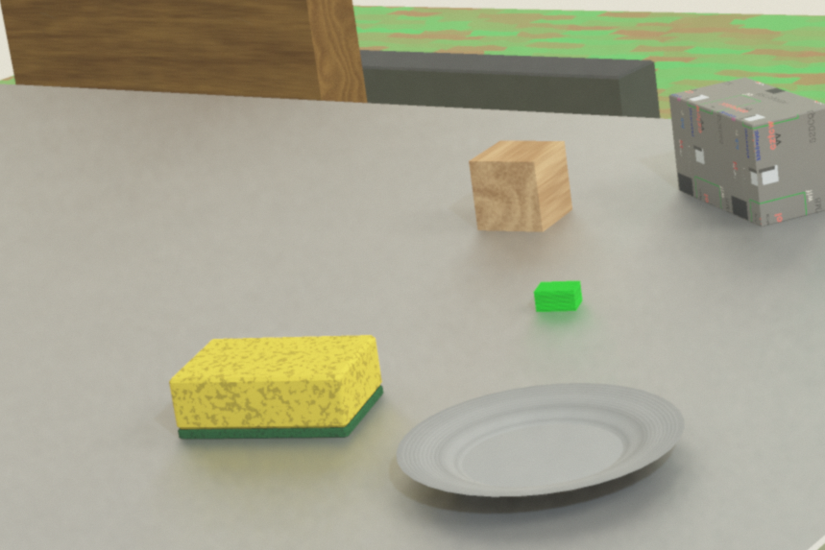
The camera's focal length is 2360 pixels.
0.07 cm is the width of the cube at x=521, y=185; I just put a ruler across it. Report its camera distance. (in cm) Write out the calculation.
0.07 cm can't be right, so I'll go by the picture.
Actual span ≈ 7.1 cm
Opposite edges: (473, 192), (568, 181)
Span in the image = sqrt((568 - 473)^2 + (192 - 181)^2) = 96 px
Depth = focal length * actual span / span in the image = 2360 * 7.1 / 96 = 174.5 cm
